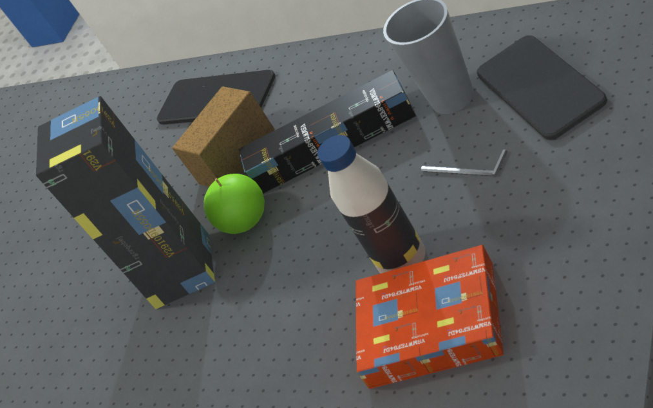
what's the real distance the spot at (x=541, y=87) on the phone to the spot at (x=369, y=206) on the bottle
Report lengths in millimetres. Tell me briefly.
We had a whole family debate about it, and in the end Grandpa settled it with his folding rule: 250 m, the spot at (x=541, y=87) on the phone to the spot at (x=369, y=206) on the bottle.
I think there's been a mix-up: it looks like 251 mm, not 250 m.
